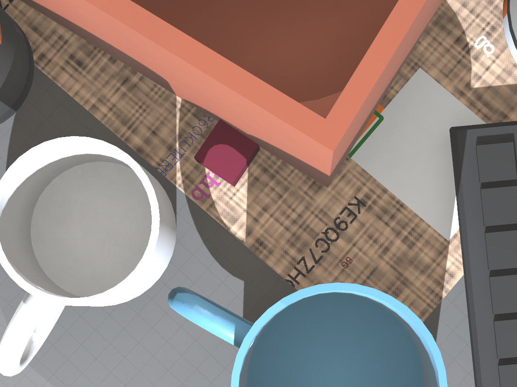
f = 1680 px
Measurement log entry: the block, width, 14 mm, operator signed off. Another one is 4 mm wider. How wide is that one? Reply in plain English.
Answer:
That would be 18 mm.
